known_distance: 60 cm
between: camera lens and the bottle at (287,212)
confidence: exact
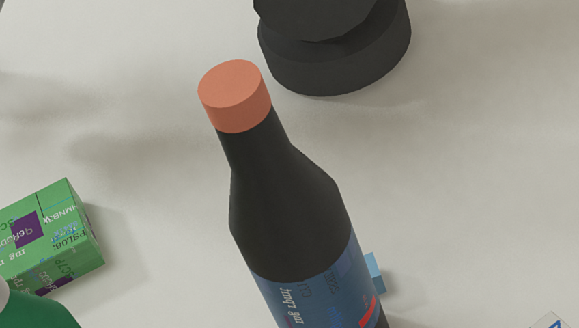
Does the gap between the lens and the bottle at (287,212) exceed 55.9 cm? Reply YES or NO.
YES
